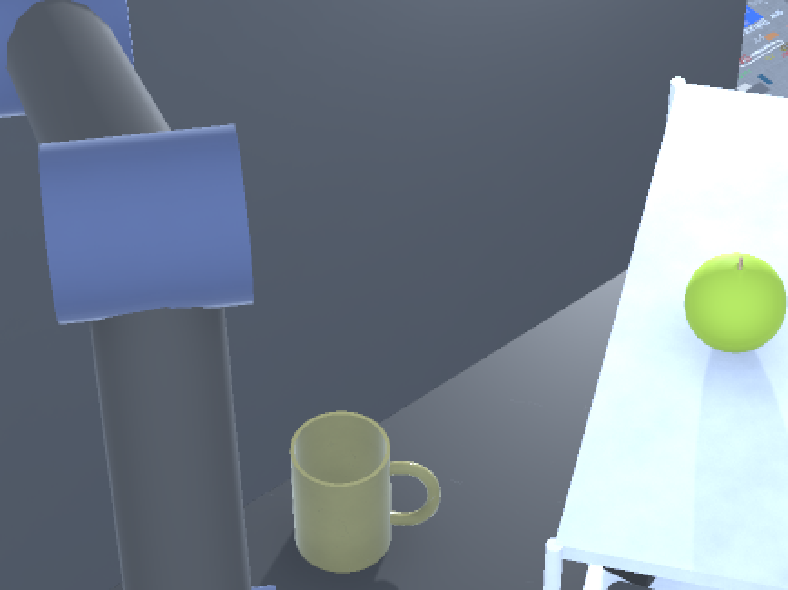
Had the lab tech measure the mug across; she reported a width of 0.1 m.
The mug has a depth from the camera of 1.6 m.
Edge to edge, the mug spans 0.1 m.
